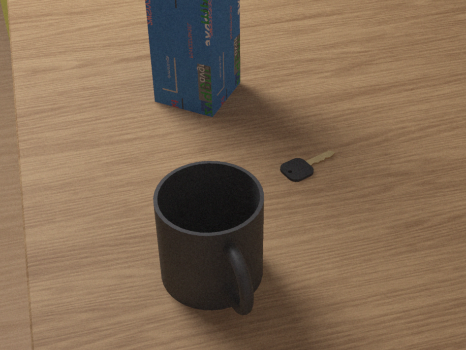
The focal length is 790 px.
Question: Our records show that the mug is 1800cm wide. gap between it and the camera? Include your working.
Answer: 1800cm can't be right, so I'll go by the picture.
Actual size ≈ 7.8 cm
Endpoints: (157, 236), (262, 238)
Apparent size = √((262 − 157)² + (238 − 236)²) = 105 px
Distance from the camera = focal length × actual size / apparent size = 790 × 7.8 / 105 = 58.7 cm
